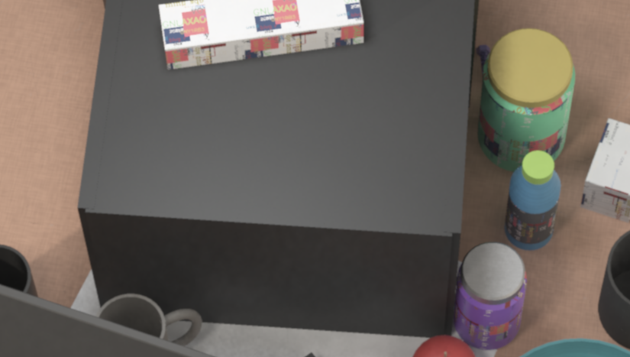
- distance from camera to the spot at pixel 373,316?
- 2.33 m.
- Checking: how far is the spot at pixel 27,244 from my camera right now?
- 2.42 m.
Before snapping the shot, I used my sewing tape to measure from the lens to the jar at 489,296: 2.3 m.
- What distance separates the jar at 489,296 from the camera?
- 2.3 m.
